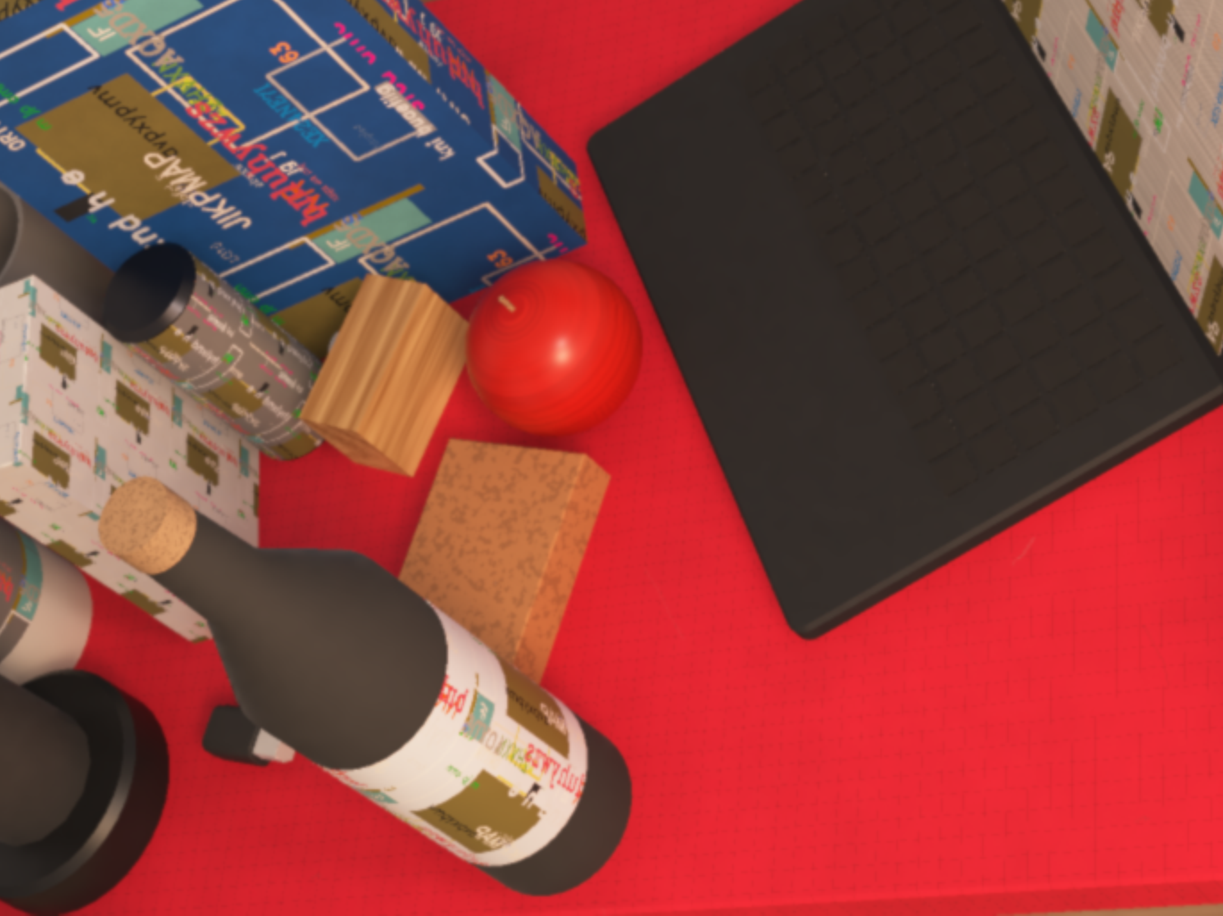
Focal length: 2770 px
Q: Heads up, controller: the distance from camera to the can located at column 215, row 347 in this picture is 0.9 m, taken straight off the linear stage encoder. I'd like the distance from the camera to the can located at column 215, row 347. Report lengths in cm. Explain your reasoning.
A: Depth = 90.0 cm (your figure)
Answer: 90.0 cm
